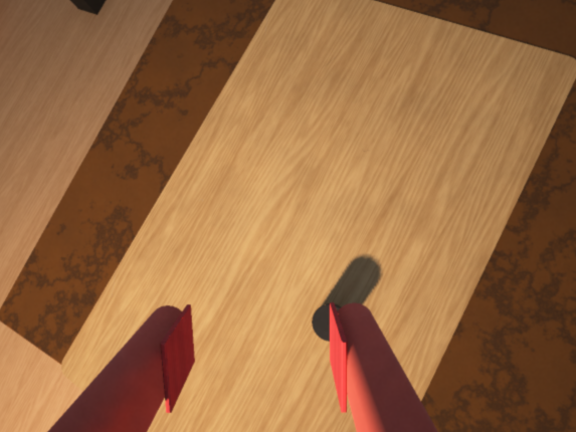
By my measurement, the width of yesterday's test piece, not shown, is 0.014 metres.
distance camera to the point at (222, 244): 0.37 metres
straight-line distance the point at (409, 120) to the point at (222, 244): 0.24 metres
